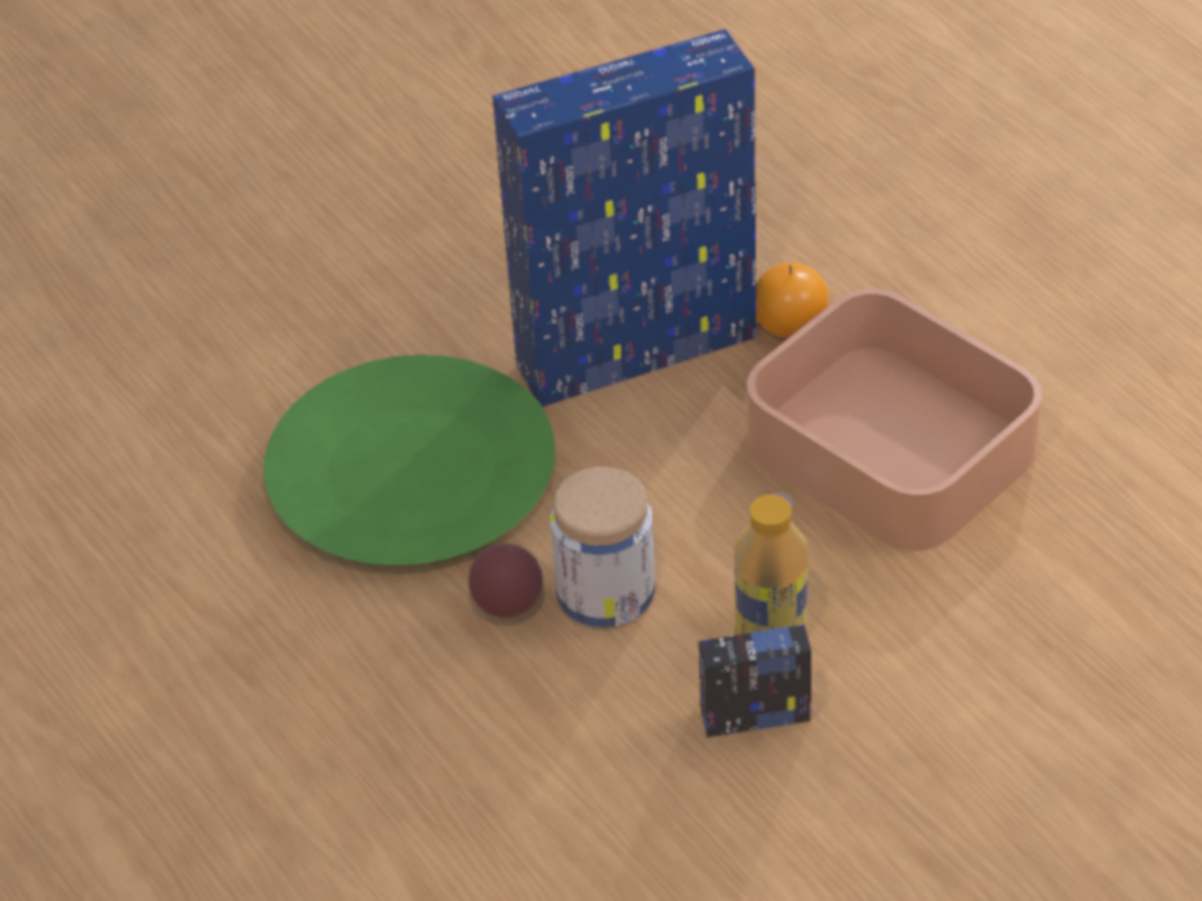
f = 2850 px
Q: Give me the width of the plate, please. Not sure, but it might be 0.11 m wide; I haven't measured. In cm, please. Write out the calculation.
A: Distance ≈ 226.5 cm
Opposite edges: (265, 459), (554, 459)
Size in pixels = 554 - 265 = 289 px
Actual size = distance · size in pixels / focal length = 226.5 · 289 / 2850 = 23.0 cm
